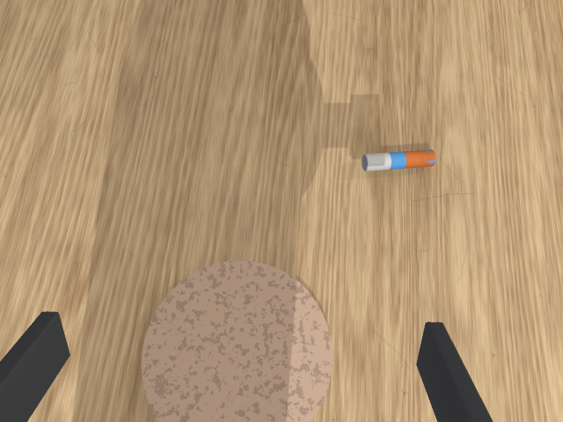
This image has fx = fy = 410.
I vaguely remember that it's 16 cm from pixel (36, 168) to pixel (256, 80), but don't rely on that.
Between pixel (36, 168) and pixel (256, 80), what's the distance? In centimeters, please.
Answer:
14.1 cm.
